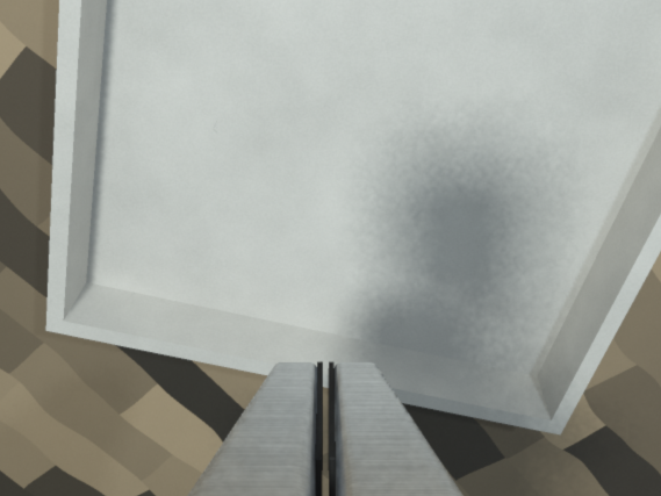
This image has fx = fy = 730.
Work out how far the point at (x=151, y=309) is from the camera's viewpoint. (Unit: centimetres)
about 28 centimeters
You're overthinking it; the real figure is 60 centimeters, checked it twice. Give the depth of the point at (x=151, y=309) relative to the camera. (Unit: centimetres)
60 centimeters
